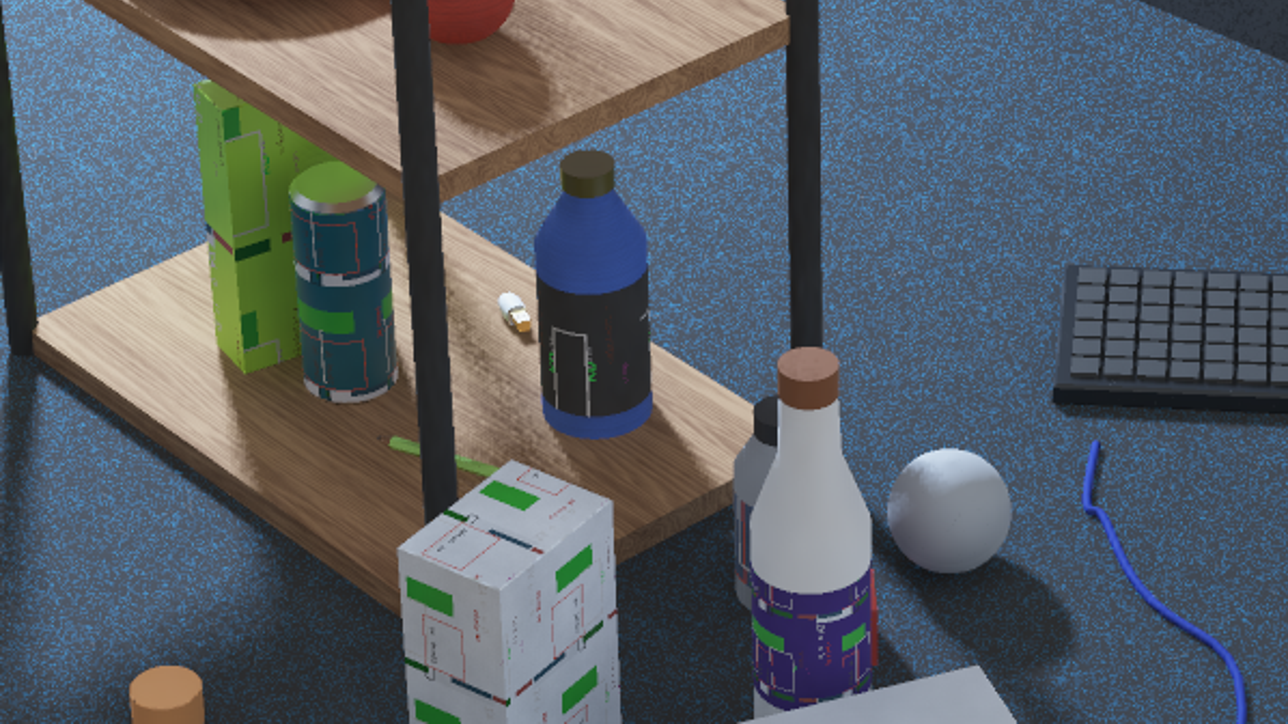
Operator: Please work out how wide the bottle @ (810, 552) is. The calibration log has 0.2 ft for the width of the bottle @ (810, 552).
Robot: 0.2 ft
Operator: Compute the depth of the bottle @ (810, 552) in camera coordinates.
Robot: Around 7.6 ft
